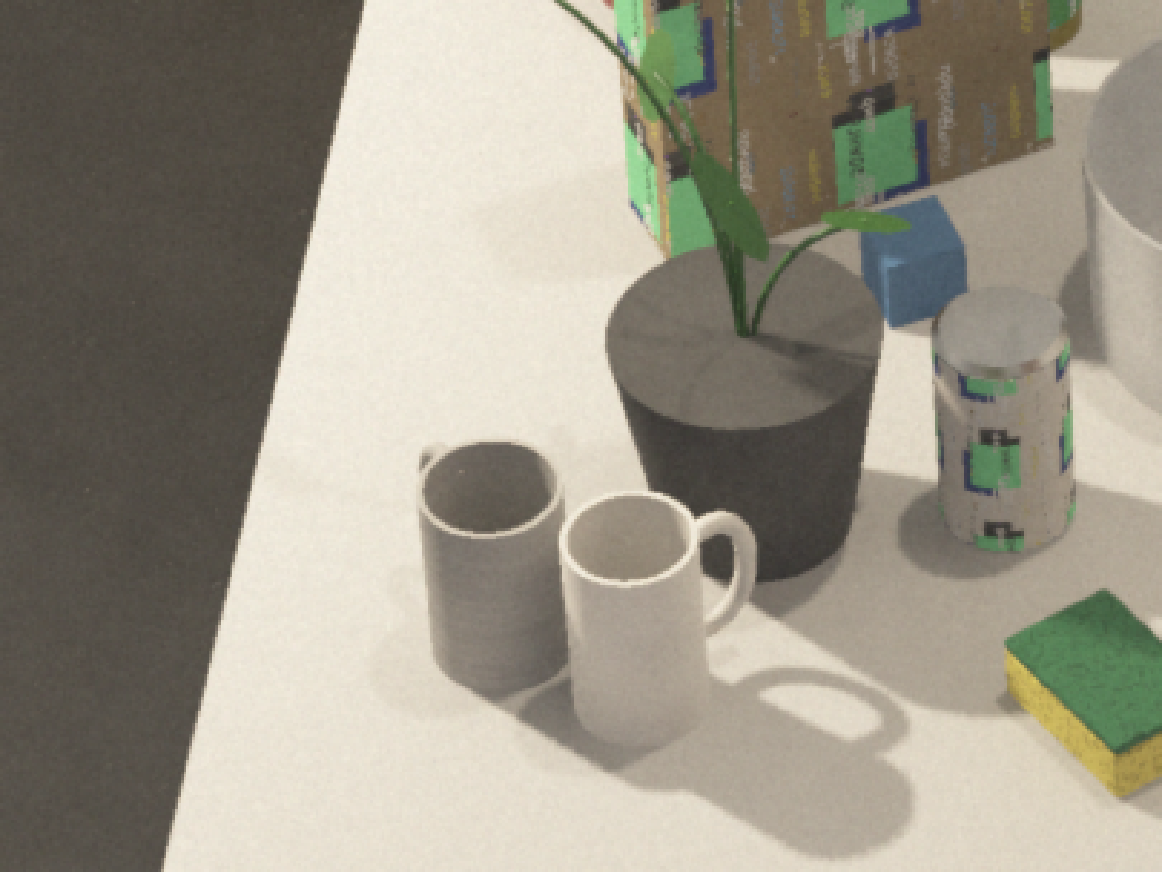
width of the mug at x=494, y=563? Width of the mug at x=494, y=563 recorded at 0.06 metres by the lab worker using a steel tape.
0.06 metres
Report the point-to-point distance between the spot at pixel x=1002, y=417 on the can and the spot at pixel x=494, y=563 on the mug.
0.24 metres
